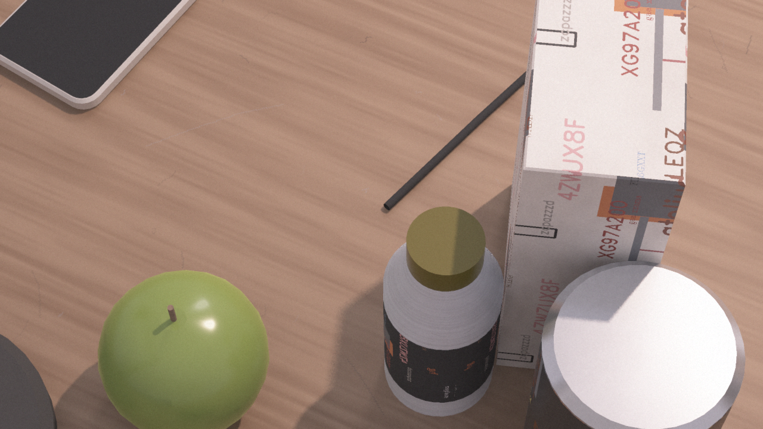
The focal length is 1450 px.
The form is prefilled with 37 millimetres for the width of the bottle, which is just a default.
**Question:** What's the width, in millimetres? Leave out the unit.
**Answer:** 47

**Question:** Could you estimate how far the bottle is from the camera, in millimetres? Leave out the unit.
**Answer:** 557

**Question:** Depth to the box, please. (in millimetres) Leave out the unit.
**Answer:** 507

